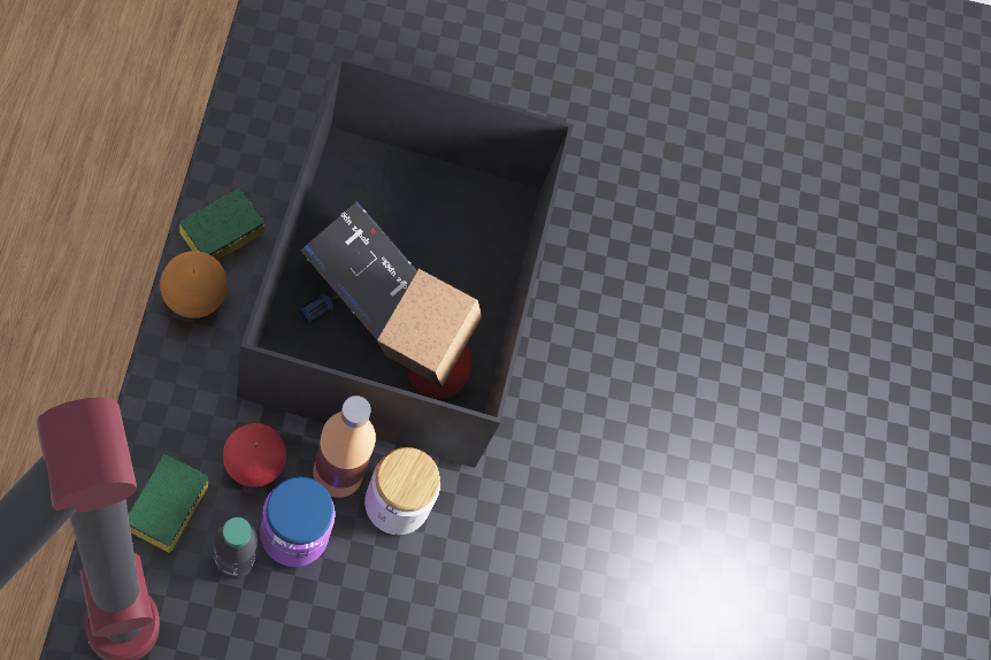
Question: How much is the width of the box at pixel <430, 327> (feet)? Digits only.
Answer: 0.3

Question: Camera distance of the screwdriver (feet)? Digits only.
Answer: 6.1

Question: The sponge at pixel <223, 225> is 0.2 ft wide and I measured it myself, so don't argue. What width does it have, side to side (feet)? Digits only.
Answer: 0.2

